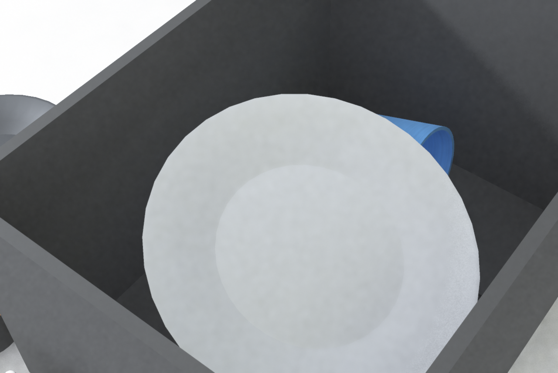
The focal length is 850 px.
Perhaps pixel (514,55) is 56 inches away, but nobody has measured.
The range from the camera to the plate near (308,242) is 24 inches.
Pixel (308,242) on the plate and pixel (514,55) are 9 inches apart.
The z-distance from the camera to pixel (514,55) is 27 inches.
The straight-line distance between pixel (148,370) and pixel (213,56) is 11 inches.
